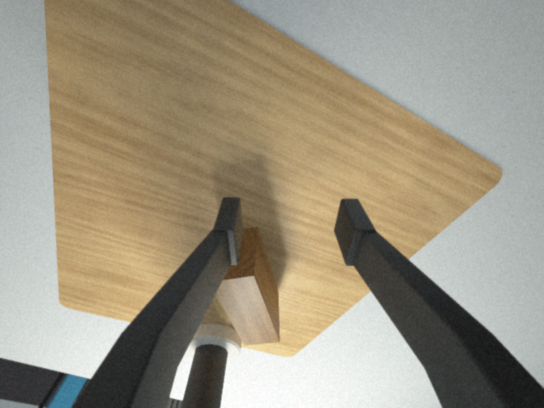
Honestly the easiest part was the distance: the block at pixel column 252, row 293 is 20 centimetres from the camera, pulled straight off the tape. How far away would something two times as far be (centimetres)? 40 centimetres.
